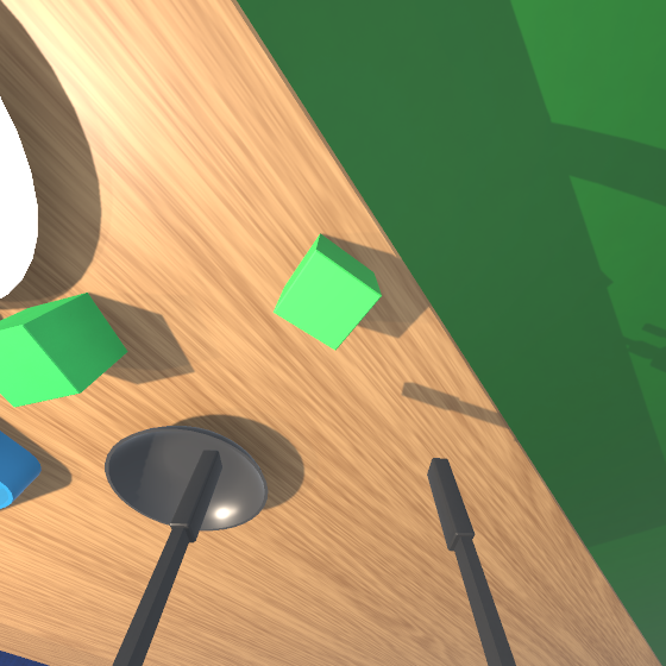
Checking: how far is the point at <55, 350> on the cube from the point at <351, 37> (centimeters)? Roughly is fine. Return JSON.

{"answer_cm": 74}

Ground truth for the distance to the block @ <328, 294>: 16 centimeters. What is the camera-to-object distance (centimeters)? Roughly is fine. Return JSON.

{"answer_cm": 16}

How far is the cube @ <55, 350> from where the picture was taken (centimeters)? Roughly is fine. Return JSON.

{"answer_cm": 18}

